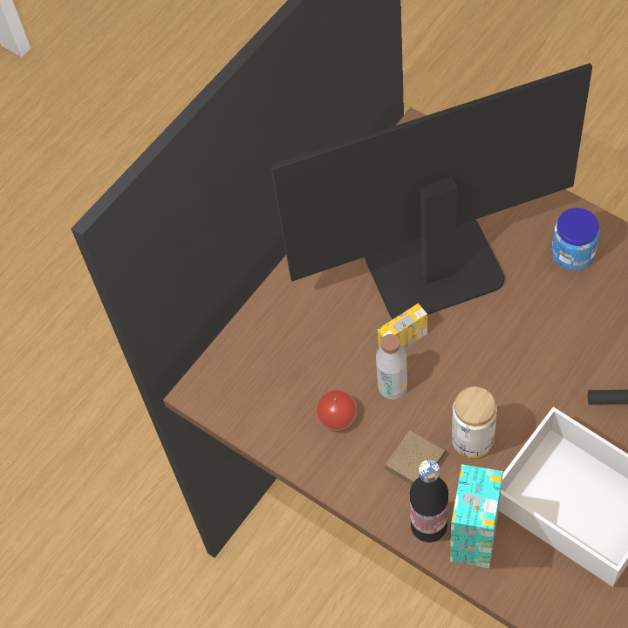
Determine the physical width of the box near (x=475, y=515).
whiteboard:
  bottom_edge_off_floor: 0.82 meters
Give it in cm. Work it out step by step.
Depth ≈ 201.8 cm
Edge pixels: (452, 512), (496, 519)
Apparent size = √((496 − 452)² + (519 − 512)²) = 45 px
Focal length ≈ 1350 px
Actual size = depth × apparent size / focal length = 201.8 × 45 / 1350 = 6.7 cm
